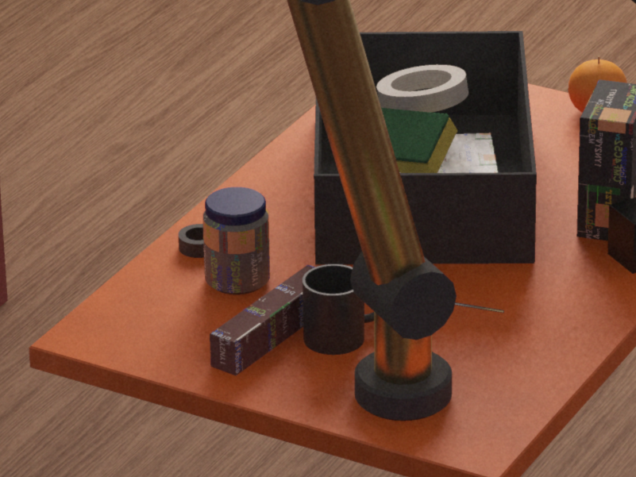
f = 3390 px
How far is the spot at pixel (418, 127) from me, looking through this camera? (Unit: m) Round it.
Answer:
4.1 metres
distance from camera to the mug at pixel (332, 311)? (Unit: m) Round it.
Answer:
3.8 metres
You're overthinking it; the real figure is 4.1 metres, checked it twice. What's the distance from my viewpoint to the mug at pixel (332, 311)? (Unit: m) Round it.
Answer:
4.1 metres
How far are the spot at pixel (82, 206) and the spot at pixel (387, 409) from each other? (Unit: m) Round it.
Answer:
2.5 metres
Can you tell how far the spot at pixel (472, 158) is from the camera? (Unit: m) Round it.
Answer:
4.5 metres
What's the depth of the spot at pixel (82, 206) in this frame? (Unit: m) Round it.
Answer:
6.5 metres
